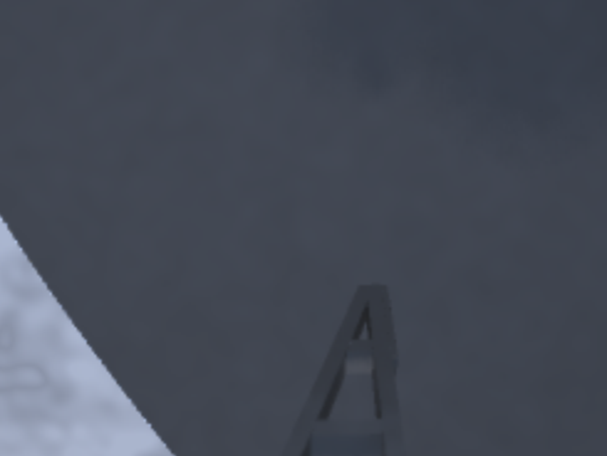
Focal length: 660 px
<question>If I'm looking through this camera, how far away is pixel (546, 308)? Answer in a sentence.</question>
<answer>It's about 157 mm away.</answer>
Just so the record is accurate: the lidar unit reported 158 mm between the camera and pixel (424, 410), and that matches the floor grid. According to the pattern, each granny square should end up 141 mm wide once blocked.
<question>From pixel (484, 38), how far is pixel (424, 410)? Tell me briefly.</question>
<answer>90 mm</answer>
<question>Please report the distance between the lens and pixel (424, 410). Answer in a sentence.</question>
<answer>That's 158 mm.</answer>
